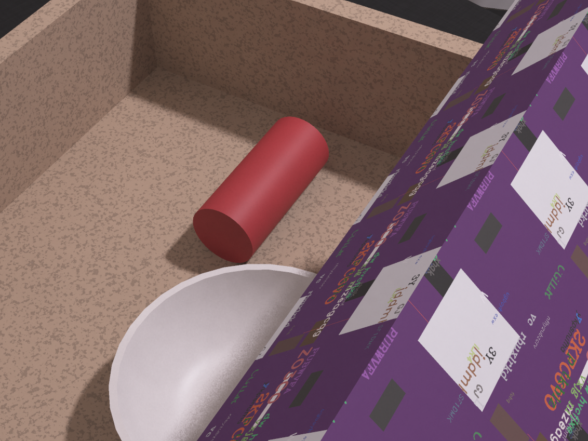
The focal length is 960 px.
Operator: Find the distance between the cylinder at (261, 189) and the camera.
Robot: around 0.422 meters
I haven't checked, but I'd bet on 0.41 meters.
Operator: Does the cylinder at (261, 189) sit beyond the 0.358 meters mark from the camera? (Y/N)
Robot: Y
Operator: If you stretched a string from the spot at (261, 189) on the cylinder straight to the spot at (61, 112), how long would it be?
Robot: around 0.116 meters
